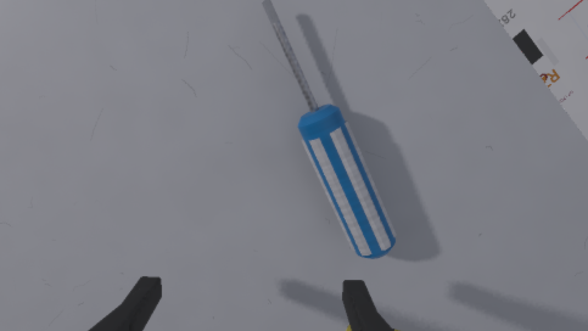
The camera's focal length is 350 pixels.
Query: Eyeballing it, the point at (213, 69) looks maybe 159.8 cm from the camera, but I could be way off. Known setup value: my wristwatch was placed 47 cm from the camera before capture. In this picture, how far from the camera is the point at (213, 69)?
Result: ~16.2 cm
